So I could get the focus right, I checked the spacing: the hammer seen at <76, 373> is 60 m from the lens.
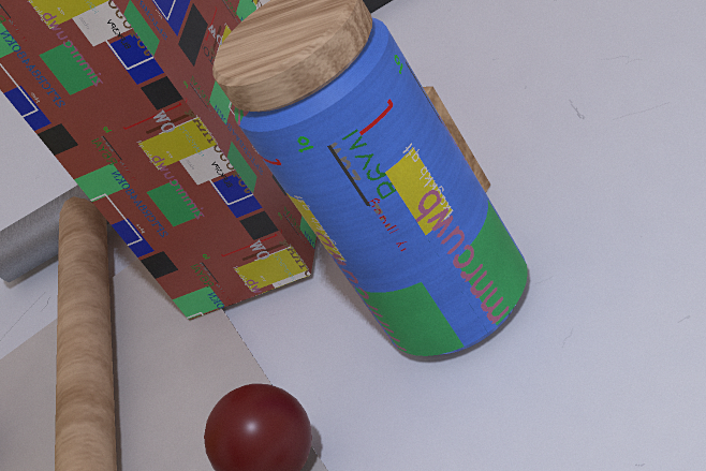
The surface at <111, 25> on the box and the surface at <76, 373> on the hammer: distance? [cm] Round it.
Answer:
16 centimetres.
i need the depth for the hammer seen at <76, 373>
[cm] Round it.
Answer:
It looks closer to 60 centimetres, so I'd double-check that 60 m.
